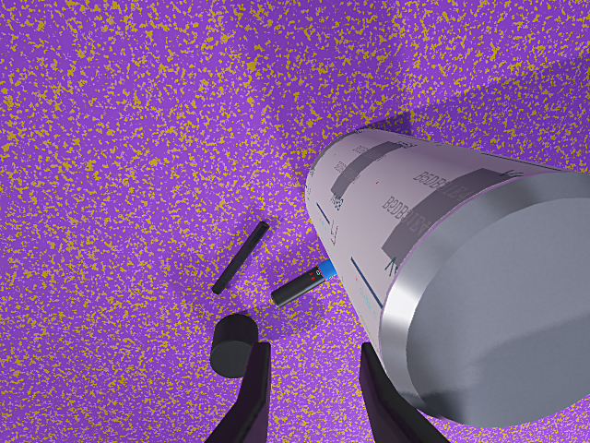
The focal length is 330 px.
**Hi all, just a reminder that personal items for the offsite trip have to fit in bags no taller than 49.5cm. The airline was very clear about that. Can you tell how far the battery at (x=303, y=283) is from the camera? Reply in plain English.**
I'd say 19cm.

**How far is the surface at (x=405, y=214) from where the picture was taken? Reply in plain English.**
Somewhere near 7.5cm.

